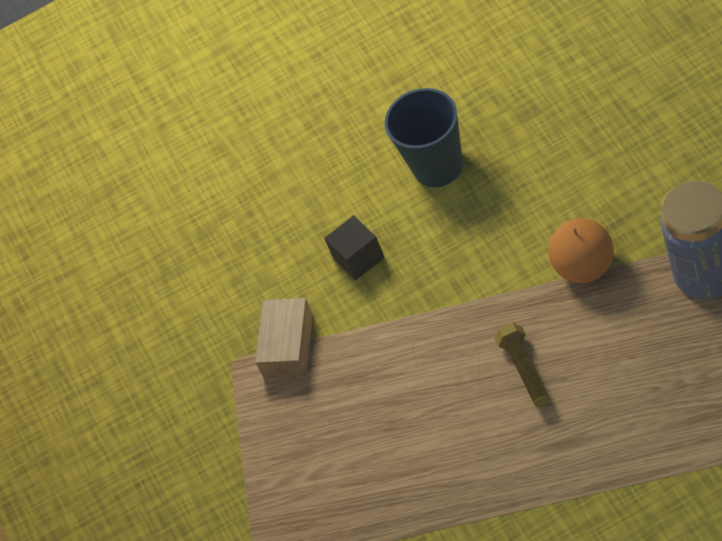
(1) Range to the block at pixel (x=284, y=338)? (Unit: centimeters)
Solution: 247 cm.
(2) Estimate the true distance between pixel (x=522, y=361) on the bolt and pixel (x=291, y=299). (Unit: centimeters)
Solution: 24 cm.
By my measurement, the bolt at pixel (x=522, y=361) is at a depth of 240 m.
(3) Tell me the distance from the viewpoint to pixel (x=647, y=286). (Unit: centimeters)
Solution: 244 cm.
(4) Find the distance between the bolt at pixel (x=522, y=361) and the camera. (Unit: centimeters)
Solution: 240 m can't be right. It looks like about 240 cm.
